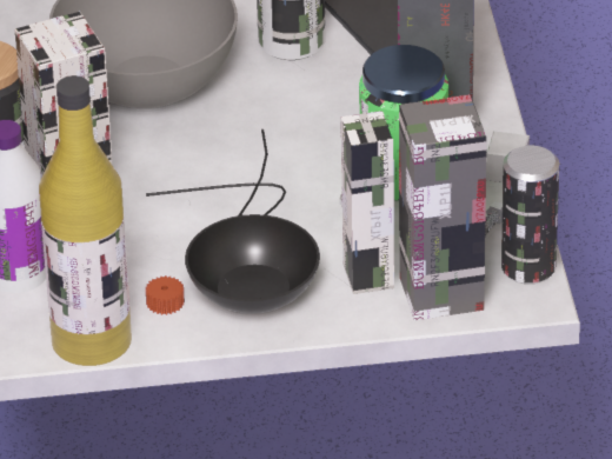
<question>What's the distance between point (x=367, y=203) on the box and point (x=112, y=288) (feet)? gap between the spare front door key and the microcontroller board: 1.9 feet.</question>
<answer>0.8 feet</answer>
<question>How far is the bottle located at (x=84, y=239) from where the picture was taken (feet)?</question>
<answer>11.1 feet</answer>
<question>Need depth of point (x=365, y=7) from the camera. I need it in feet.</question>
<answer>12.8 feet</answer>
